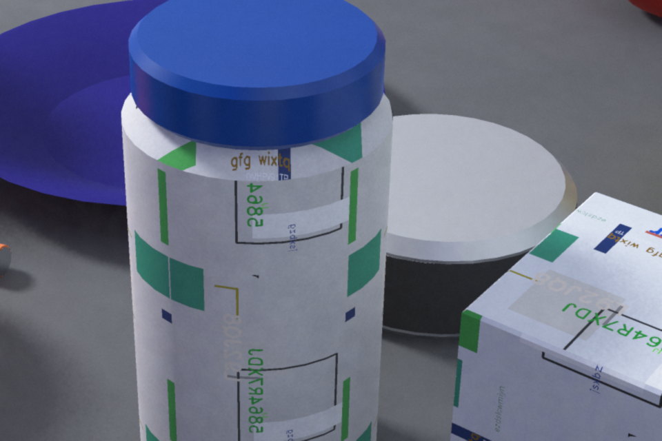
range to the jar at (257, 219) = 31.9 centimeters
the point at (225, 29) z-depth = 33 centimeters
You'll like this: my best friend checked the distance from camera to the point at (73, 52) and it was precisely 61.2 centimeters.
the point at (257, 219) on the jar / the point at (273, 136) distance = 2.1 centimeters
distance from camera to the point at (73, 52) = 61.2 centimeters
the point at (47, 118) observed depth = 58.1 centimeters
